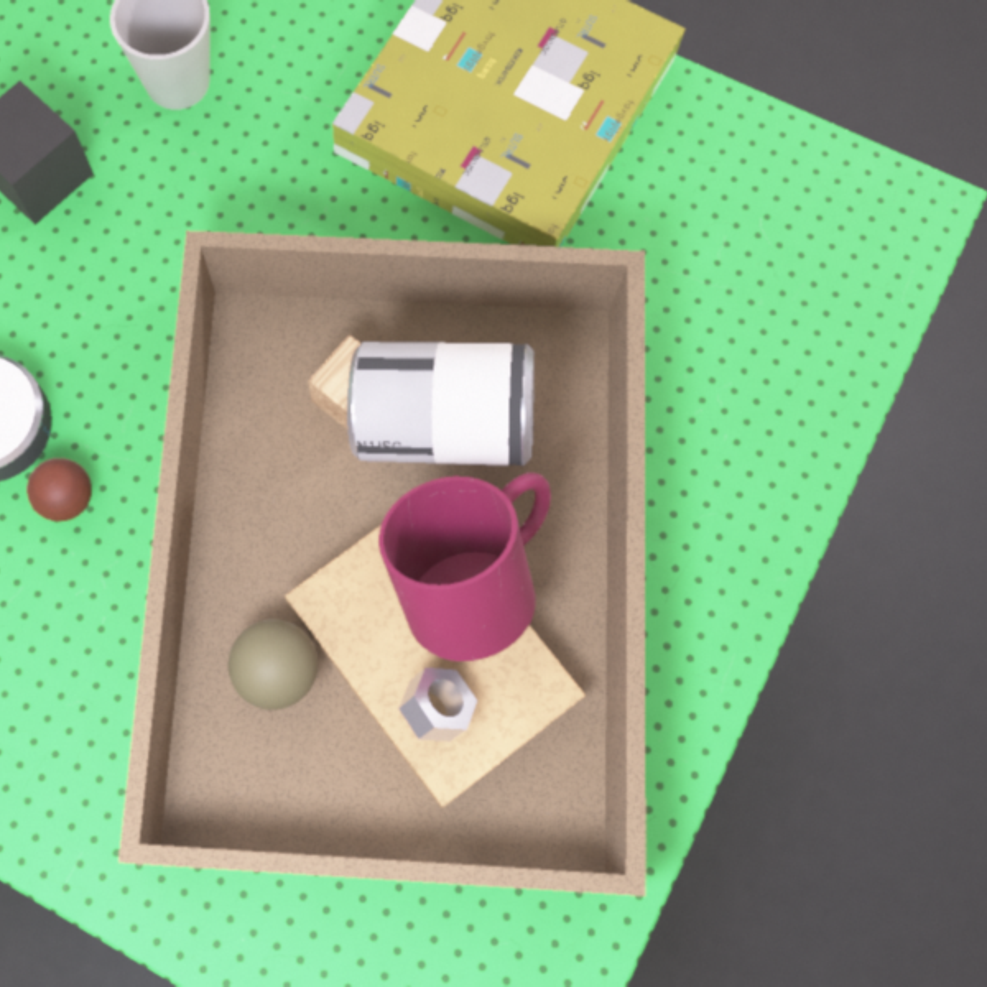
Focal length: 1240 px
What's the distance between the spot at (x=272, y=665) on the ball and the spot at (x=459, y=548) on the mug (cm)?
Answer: Approximately 14cm.
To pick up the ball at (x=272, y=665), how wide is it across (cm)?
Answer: Maybe 5.4cm.
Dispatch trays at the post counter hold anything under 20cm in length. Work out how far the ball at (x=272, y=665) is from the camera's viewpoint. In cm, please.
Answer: Around 75.6cm.
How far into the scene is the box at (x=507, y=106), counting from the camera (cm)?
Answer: Maybe 87.8cm.
